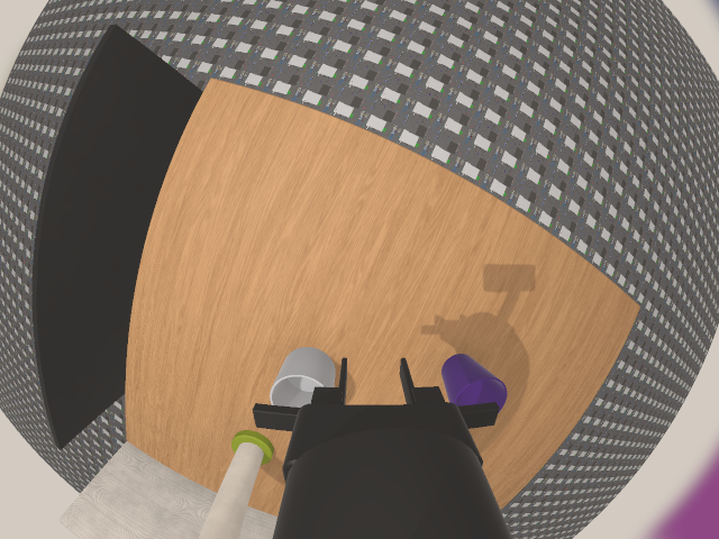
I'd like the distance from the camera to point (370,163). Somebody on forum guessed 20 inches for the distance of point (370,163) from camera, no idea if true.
Approx. 16.8 inches
